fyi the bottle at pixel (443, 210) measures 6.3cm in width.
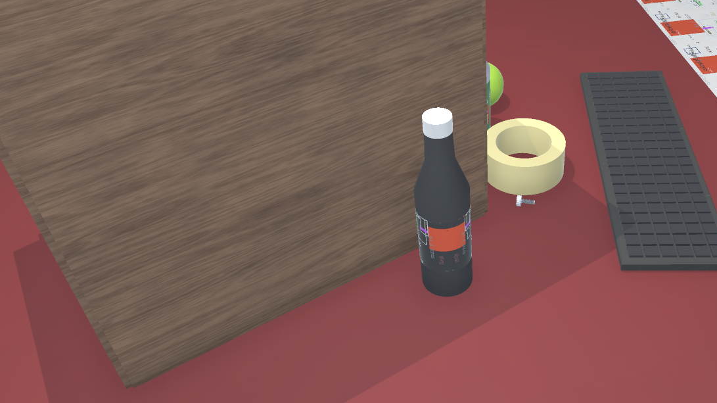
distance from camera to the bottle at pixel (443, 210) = 80.7cm
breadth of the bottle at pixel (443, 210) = 6.3cm
